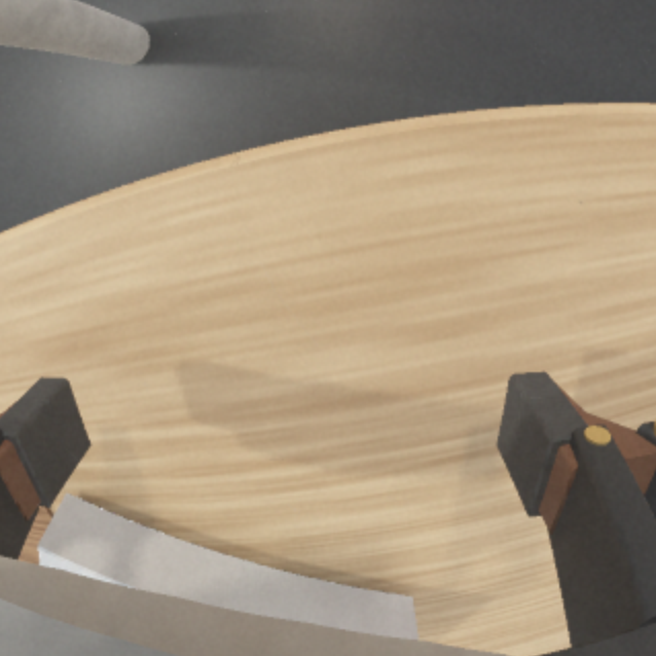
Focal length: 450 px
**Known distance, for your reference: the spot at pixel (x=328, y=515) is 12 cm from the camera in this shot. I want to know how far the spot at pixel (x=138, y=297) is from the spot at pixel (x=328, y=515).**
7.8 cm

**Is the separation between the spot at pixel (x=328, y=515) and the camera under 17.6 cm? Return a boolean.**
true

